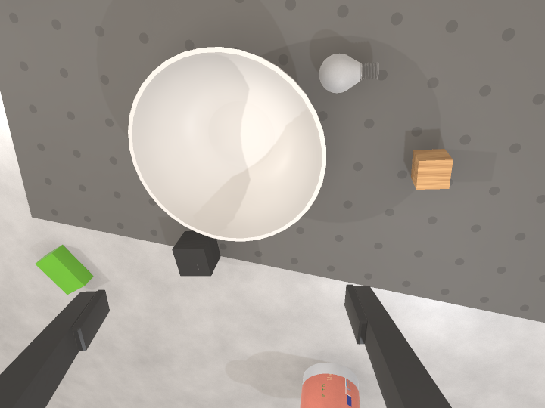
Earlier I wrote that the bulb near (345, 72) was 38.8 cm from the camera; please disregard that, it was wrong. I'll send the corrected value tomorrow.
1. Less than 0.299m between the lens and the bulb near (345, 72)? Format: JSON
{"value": true}
